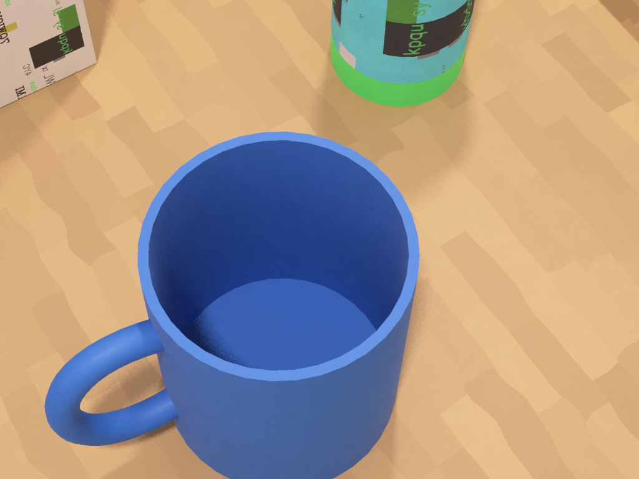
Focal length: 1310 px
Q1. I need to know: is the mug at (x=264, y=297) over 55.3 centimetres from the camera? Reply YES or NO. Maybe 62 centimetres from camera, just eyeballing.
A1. NO

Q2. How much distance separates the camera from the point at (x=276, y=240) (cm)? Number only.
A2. 43.3

